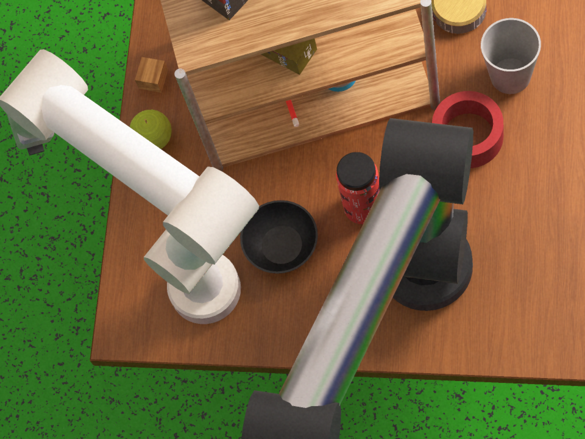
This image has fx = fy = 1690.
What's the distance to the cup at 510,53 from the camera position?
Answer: approximately 2.6 metres
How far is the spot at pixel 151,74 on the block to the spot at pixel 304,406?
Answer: approximately 0.68 metres
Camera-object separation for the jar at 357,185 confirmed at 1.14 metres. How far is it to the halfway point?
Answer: 0.57 metres
